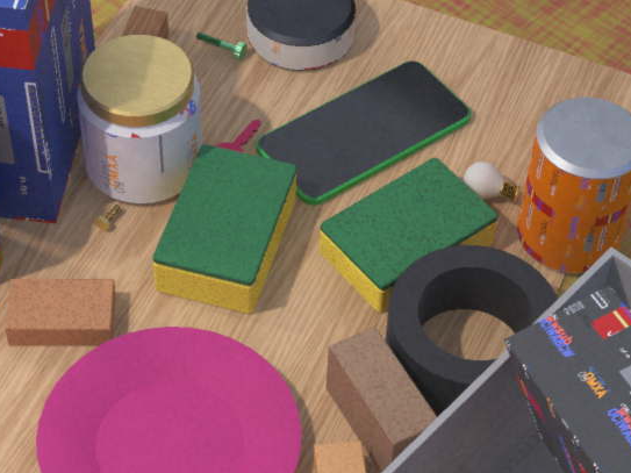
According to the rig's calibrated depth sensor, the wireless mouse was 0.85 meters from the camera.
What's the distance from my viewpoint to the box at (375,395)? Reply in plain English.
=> Maybe 1.028 meters.
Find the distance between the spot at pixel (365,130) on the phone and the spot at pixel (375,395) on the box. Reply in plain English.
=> Estimated: 0.268 meters.
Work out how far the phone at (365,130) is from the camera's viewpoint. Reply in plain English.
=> The phone at (365,130) sits about 1.227 meters away.
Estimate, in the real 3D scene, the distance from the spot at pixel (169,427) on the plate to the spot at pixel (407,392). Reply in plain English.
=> 0.159 meters
